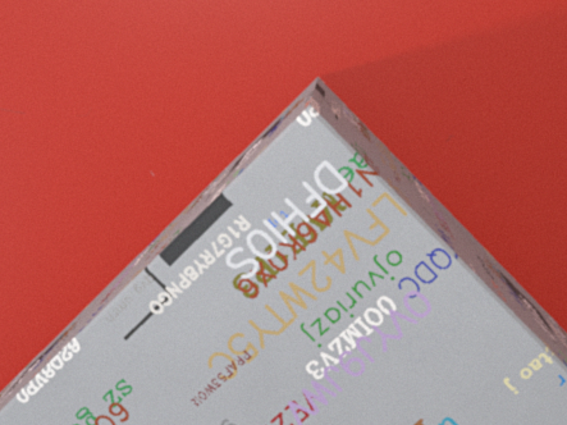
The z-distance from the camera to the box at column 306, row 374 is 190 millimetres.
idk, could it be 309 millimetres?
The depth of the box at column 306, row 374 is 190 millimetres.
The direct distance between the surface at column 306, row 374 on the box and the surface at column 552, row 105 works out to 120 millimetres.
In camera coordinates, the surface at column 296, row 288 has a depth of 186 millimetres.
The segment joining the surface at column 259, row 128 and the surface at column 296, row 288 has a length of 89 millimetres.
